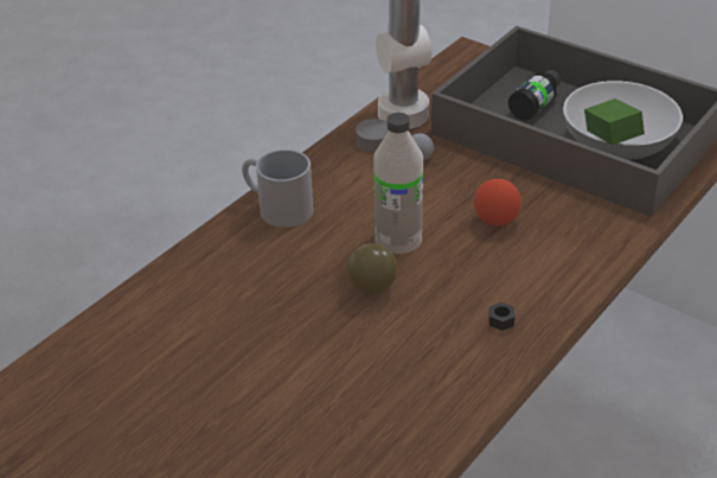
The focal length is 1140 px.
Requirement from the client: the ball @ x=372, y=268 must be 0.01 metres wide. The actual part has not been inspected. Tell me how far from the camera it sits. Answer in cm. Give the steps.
True size ~ 6.3 cm
Edges: (347, 268), (396, 268)
Size in pixels = 396 - 347 = 49 px
Depth = focal length * true size / size in pixels = 1140 * 6.3 / 49 = 146.6 cm
